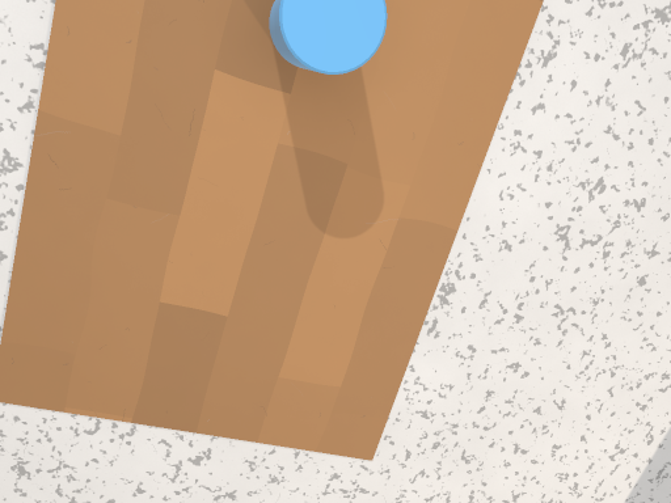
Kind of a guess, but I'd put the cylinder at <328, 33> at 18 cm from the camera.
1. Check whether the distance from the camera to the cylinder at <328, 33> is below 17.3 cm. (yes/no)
no
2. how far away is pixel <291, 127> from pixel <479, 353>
18.1 cm
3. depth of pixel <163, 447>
35.4 cm
